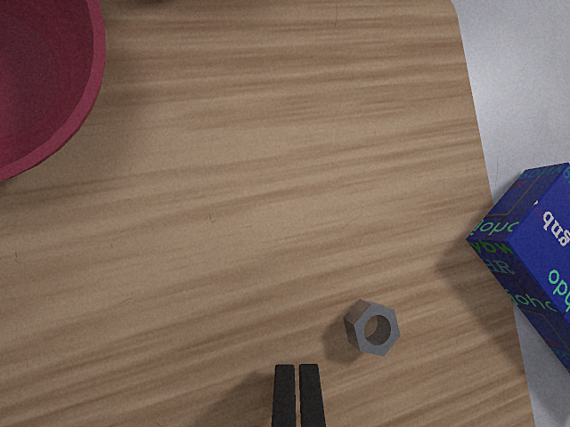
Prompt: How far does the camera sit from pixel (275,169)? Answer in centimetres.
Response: 13.3 cm

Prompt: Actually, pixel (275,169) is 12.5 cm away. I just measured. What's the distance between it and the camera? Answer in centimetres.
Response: 12.5 cm

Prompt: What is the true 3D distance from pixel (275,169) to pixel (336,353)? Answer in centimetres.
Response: 7.7 cm

